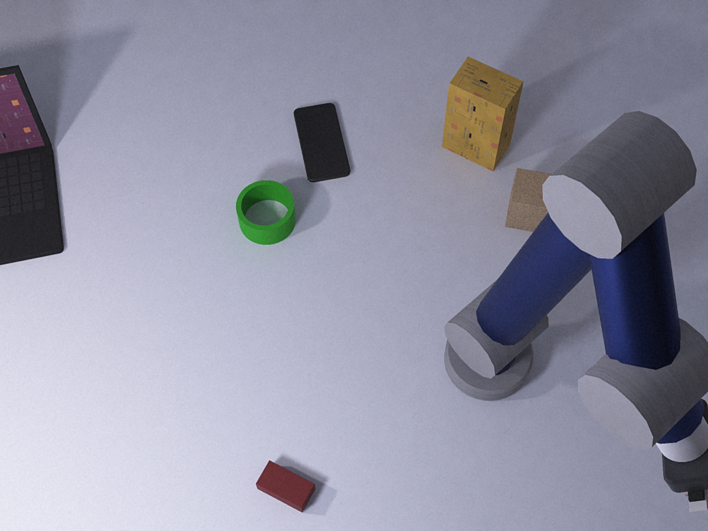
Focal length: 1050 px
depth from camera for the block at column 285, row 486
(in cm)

That's 147.7 cm.

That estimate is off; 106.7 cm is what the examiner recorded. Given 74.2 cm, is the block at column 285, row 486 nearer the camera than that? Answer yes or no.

No

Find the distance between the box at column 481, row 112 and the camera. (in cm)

118 cm.

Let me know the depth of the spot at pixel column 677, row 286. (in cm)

118.9 cm from the camera.

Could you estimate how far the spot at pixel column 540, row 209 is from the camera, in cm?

The camera is 117.8 cm from the spot at pixel column 540, row 209.

